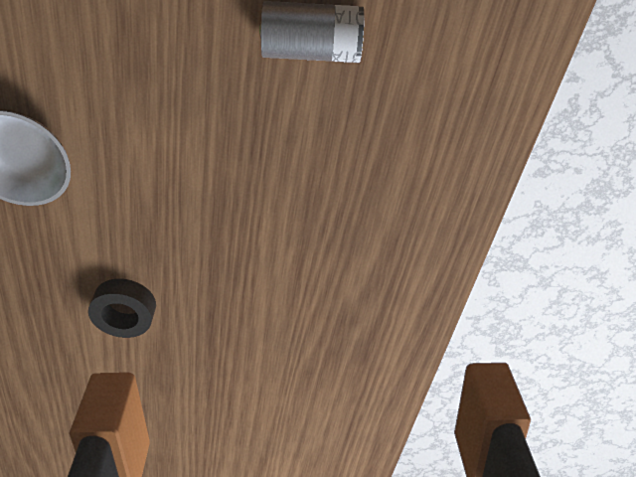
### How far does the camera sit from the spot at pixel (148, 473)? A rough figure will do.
About 72cm

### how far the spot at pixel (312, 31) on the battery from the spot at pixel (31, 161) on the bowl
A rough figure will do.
About 24cm

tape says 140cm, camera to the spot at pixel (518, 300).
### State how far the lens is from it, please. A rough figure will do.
140cm

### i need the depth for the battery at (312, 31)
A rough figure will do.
About 36cm

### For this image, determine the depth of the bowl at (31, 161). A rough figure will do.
About 45cm

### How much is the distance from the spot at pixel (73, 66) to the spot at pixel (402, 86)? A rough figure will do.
About 22cm

